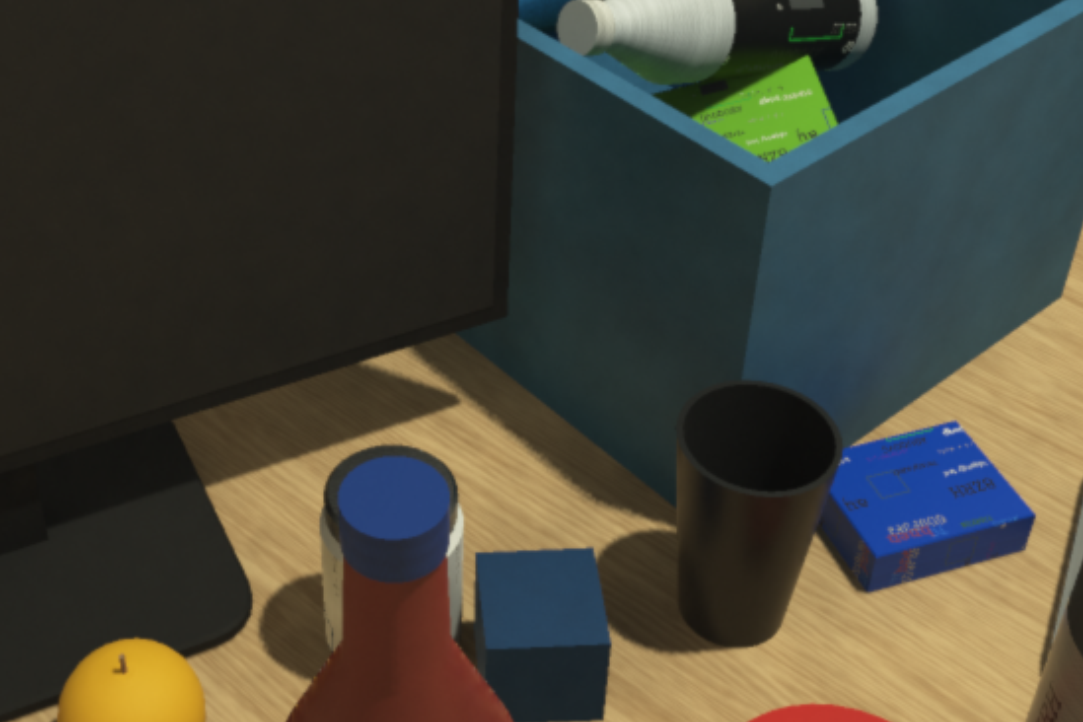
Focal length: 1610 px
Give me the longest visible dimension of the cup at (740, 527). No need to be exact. About 0.12 metres.
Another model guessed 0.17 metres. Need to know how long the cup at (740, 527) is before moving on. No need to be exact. About 0.12 metres.
